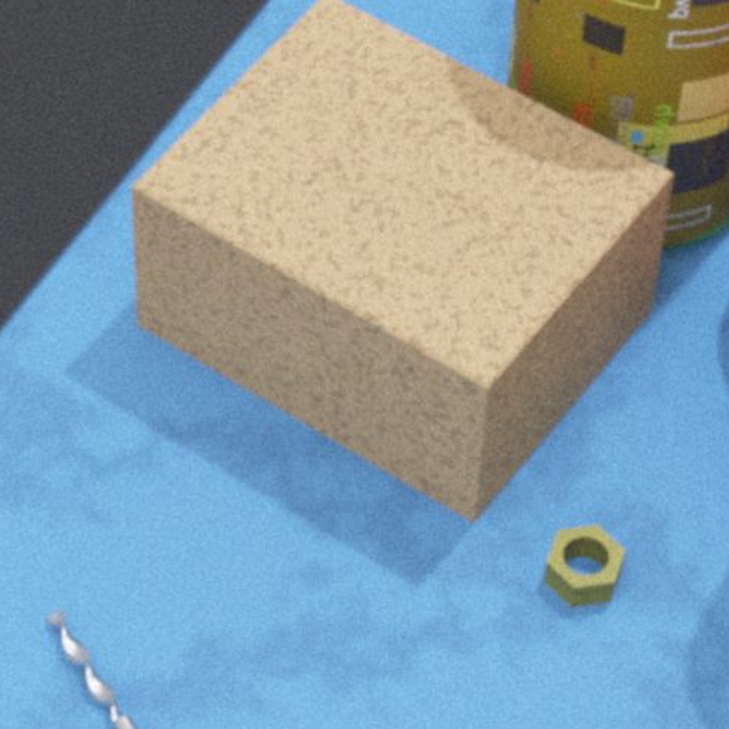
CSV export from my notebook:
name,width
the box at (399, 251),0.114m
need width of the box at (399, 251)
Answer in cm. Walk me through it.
Physical span = 11.4 cm (given)
There's nothing to calculate: the width is 11.4 cm.
